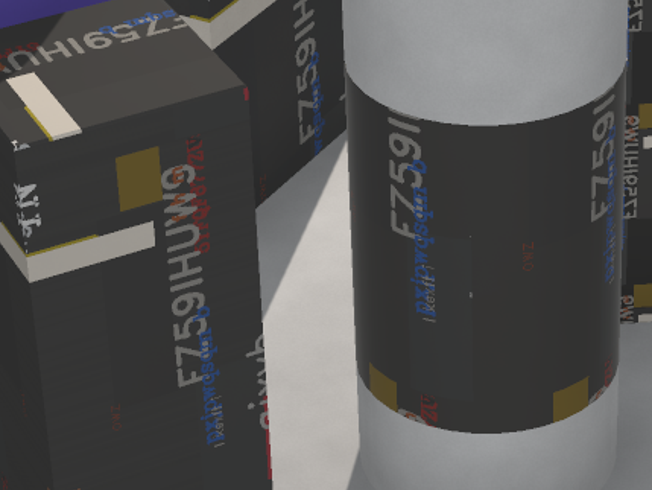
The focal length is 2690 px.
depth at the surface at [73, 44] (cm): 77.4
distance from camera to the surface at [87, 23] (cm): 78.4
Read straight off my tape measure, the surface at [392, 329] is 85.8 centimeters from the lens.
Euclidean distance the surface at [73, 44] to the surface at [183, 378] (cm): 10.3
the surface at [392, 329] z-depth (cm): 85.8
